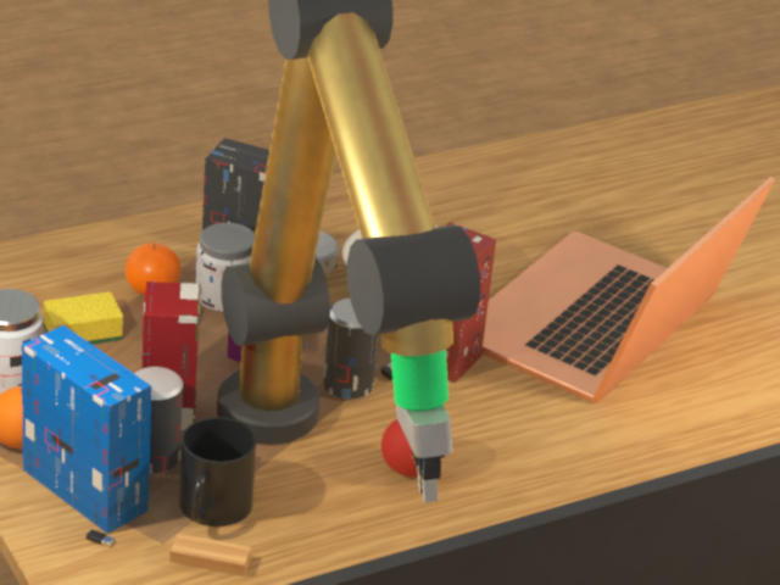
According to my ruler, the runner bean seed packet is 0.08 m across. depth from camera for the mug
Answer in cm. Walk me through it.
True size: about 8.7 cm
Edges: (181, 469), (254, 474)
Size in pixels = sqrt((254 - 181)^2 + (474 - 469)^2) = 73 px
Focal length: about 2260 px
Depth = focal length * true size / size in pixels = 2260 * 8.7 / 73 = 269.3 cm
